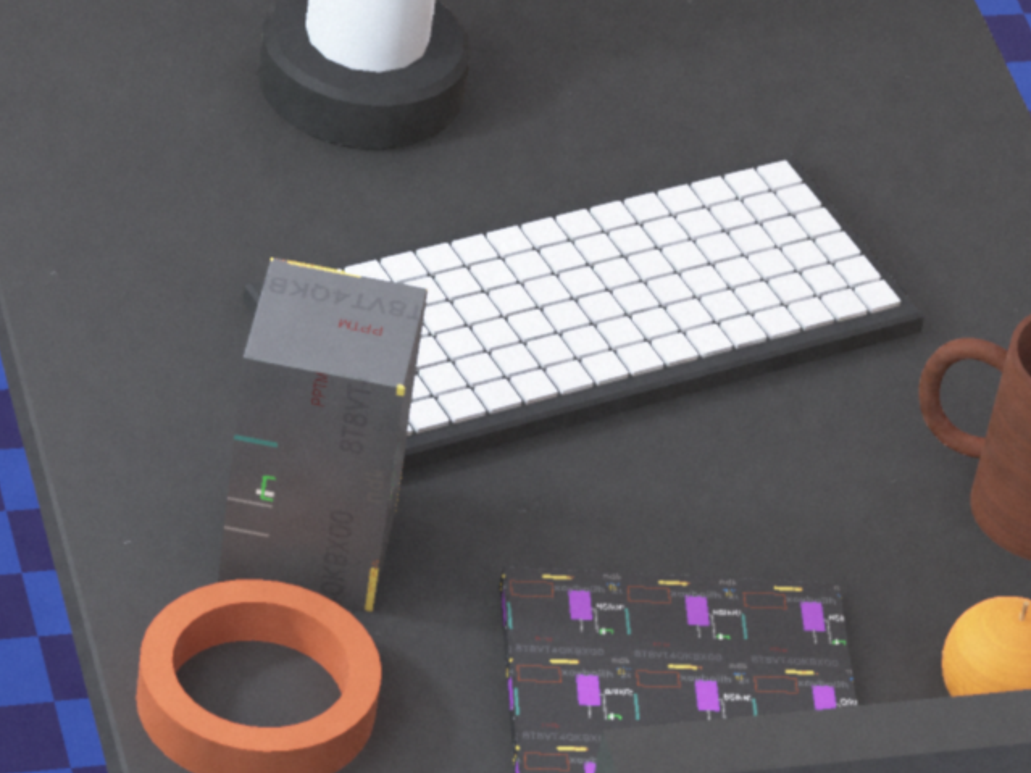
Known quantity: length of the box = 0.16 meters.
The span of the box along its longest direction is 0.16 meters.
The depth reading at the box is 2.29 meters.
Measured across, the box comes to 0.08 meters.
